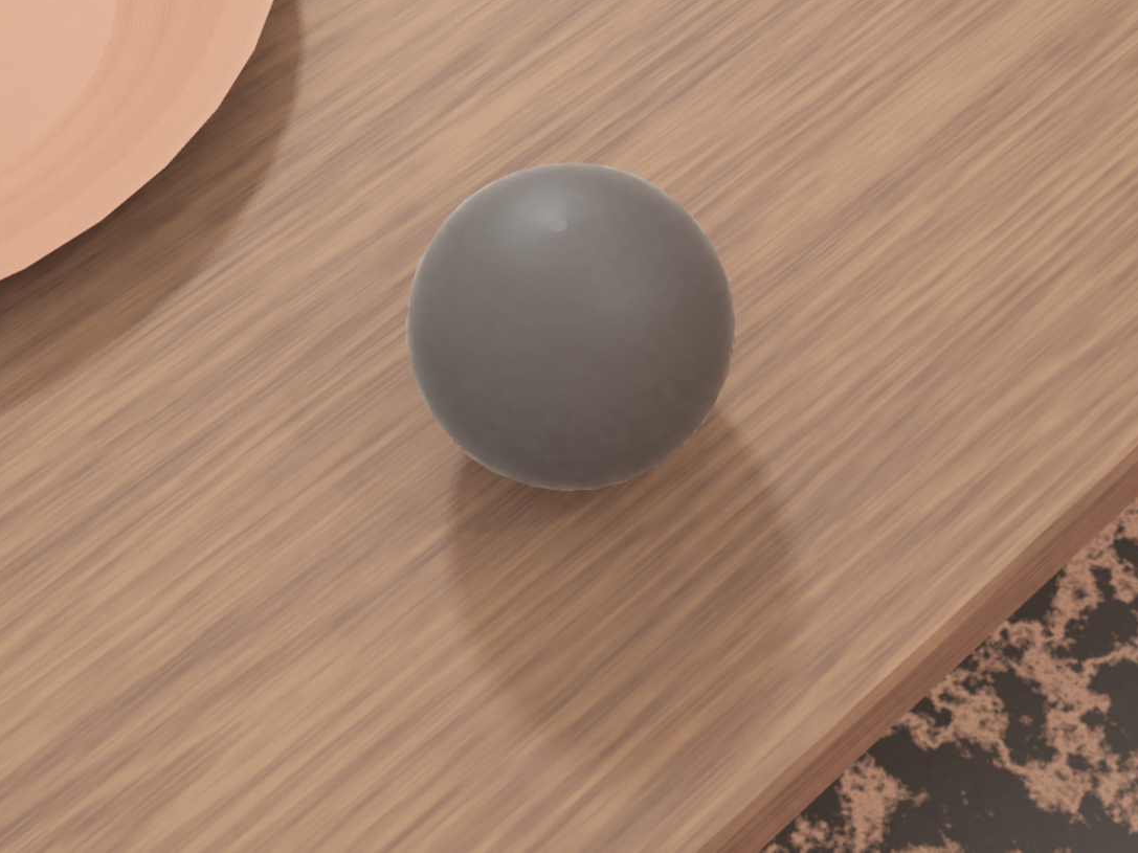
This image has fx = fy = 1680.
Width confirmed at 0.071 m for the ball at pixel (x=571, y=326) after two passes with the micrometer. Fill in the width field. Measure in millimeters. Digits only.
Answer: 71
